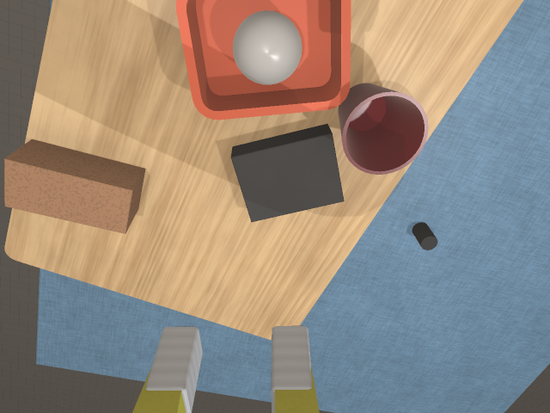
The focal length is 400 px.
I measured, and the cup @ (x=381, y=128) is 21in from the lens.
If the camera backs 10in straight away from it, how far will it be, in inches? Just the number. 31
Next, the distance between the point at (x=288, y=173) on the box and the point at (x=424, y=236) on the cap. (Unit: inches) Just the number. 9.2
